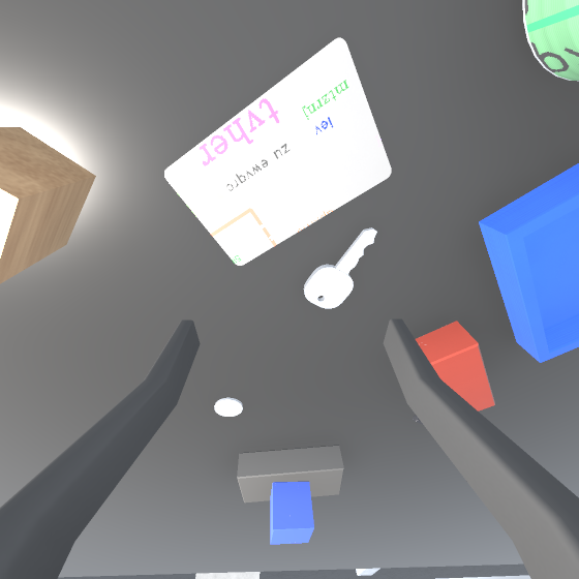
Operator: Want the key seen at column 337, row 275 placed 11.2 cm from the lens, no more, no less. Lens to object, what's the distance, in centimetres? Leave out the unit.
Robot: 14.1
